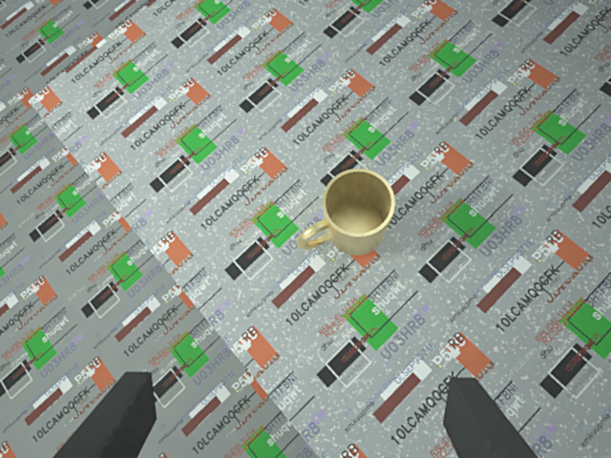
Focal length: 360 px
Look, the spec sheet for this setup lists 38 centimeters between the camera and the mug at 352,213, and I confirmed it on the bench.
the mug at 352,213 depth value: 38 centimeters.
